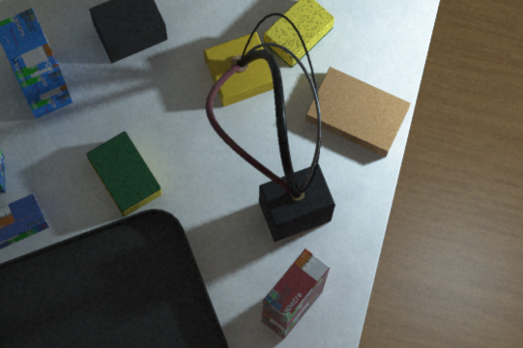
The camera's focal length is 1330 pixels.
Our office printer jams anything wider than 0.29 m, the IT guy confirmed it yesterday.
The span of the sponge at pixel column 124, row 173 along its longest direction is 0.11 m.
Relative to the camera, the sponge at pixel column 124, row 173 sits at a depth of 1.94 m.
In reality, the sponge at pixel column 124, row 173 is 0.07 m wide.
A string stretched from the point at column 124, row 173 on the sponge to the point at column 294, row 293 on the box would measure 0.34 m.
